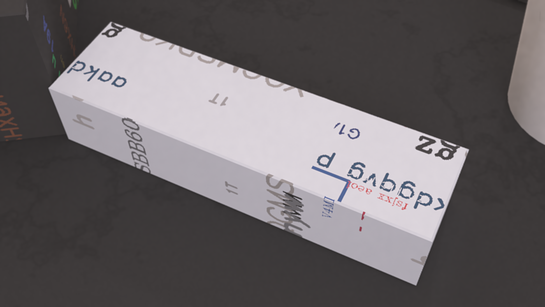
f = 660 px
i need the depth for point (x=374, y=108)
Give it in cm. That's 33.3 centimeters.
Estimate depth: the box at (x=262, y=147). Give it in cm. 27.1 centimeters.
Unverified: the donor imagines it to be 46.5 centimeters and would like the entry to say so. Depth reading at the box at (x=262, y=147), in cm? The depth is 27.1 centimeters.
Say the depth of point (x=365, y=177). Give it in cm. 26.2 centimeters from the camera.
